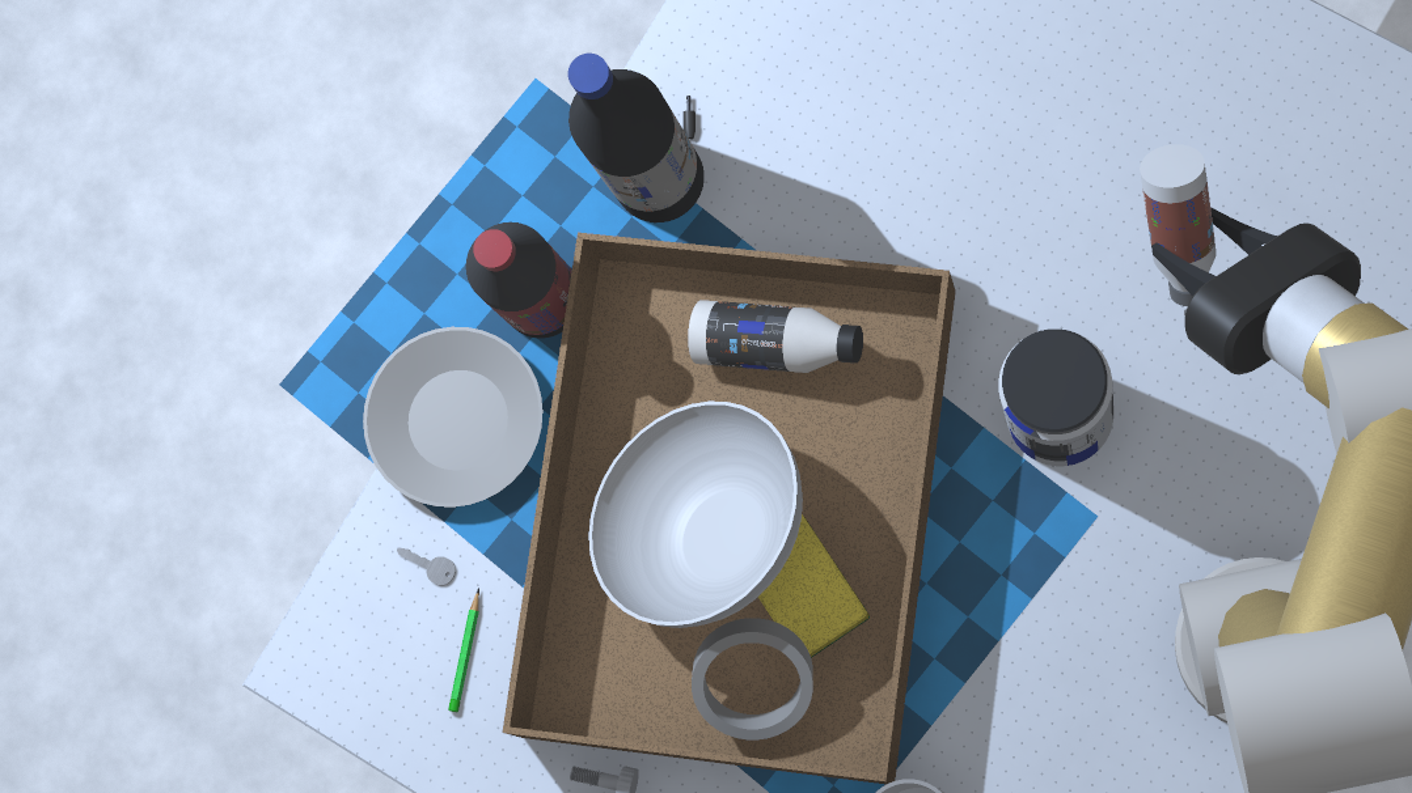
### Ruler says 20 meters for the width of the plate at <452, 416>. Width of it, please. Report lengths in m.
About 0.15 meters, going by the photo. Is 20 meters a typo?

